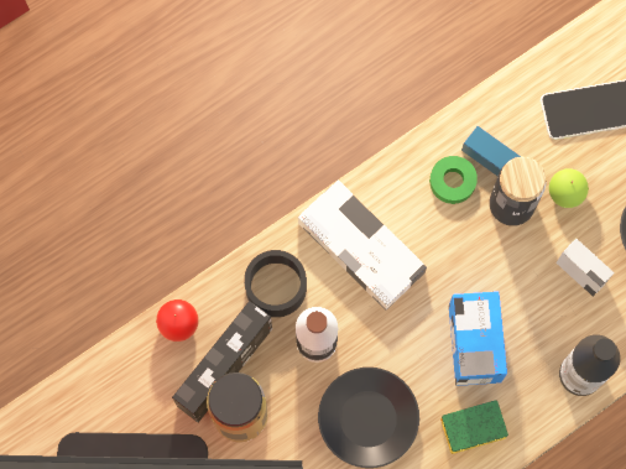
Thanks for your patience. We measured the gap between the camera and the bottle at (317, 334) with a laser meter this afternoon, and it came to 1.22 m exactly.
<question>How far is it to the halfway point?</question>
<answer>It works out to 0.61 m.</answer>
